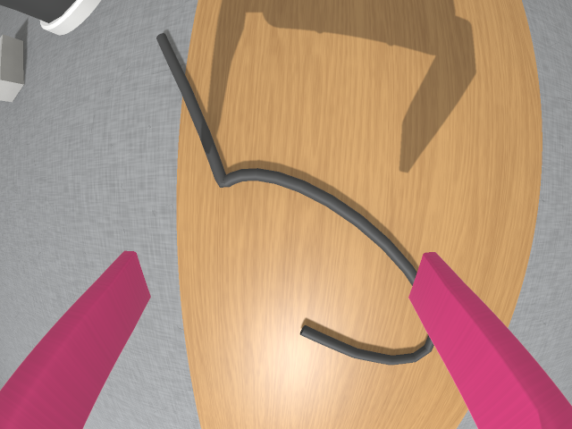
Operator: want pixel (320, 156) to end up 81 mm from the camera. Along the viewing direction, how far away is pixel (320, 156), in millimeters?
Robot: 141 mm
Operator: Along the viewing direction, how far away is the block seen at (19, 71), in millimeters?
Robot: 154 mm
